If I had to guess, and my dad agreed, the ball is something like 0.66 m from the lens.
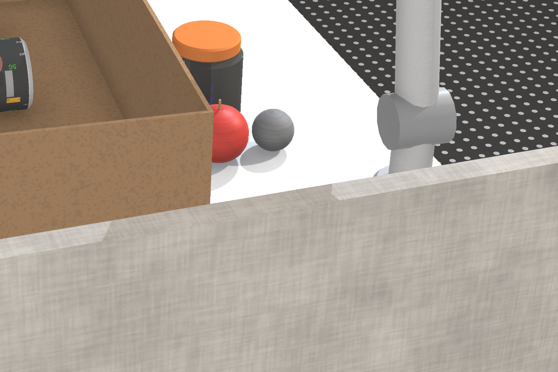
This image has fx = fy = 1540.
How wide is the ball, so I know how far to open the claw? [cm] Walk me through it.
Depth ≈ 153.1 cm
Edge pixels: (258, 144), (287, 115)
Span in pixels = √((287 - 258)² + (144 - 115)²) = 41 px
Real span = depth × span in pixels / focal length = 153.1 × 41 / 1540 = 4.1 cm
